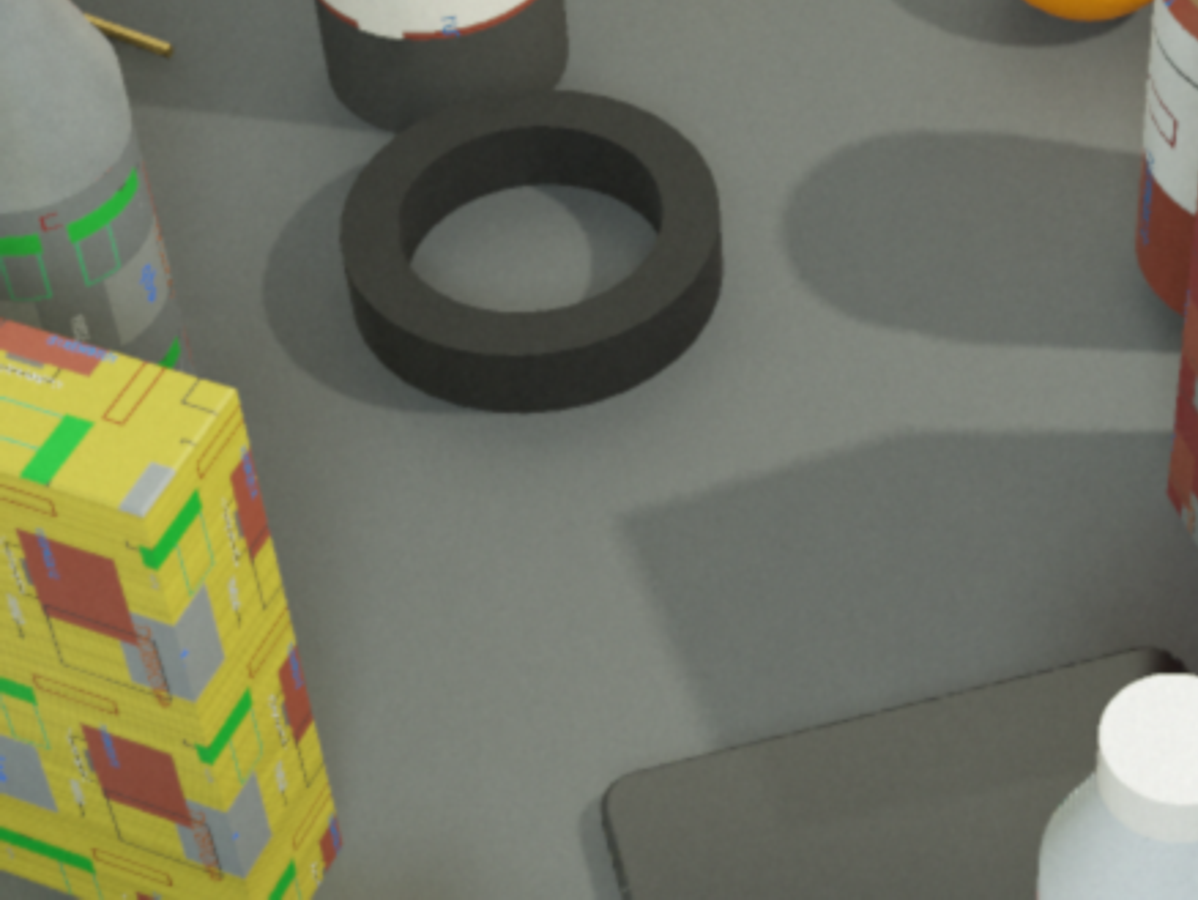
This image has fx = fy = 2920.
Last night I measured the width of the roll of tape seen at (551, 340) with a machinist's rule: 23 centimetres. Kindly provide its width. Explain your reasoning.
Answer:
True size ≈ 23.0 cm (your figure)
So the width is 23.0 cm.
